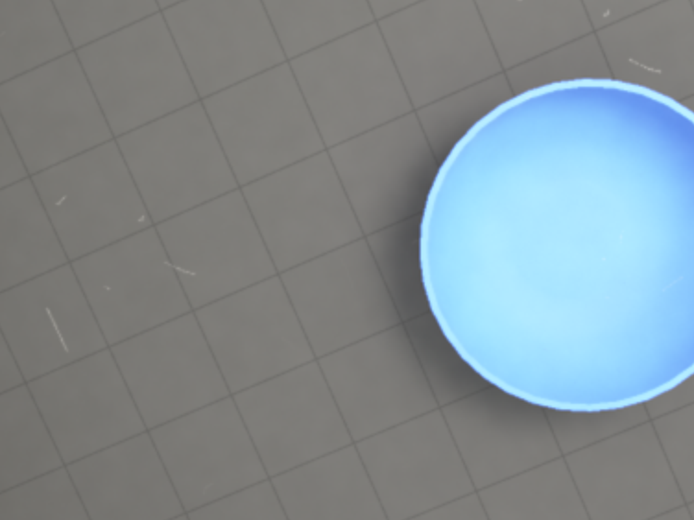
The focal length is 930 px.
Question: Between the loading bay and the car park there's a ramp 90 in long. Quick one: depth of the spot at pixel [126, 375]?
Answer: 19 in

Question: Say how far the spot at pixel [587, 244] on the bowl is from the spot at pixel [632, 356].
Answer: 2.3 in

